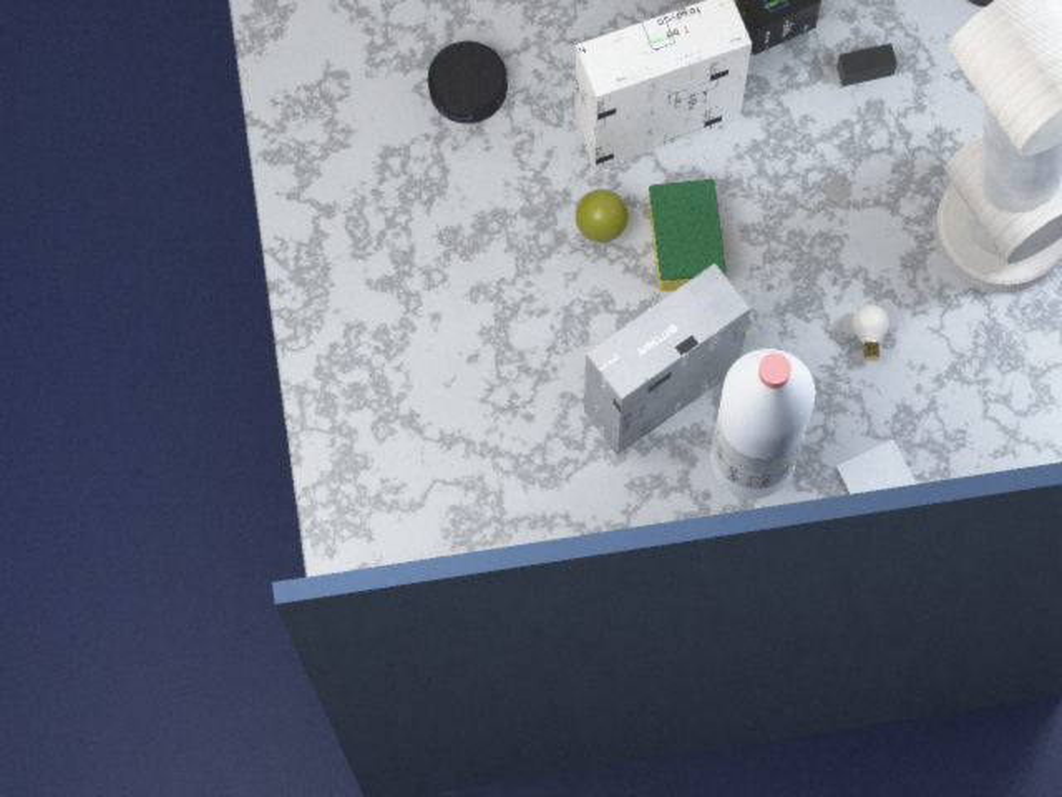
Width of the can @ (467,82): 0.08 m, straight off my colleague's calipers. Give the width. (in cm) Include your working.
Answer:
True size ≈ 8.0 cm, as given
There's nothing to calculate: the width is 8.0 cm.
